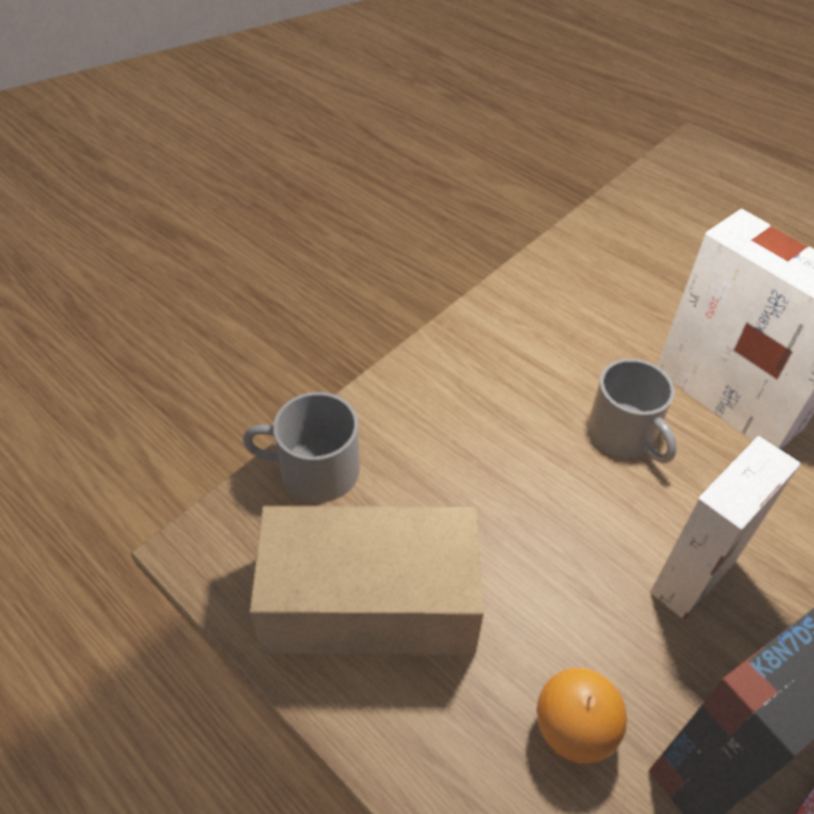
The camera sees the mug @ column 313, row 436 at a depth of 90.6 centimetres.
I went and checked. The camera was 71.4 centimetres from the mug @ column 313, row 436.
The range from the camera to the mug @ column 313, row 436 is 71.4 centimetres.
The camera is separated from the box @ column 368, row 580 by 55.4 centimetres.
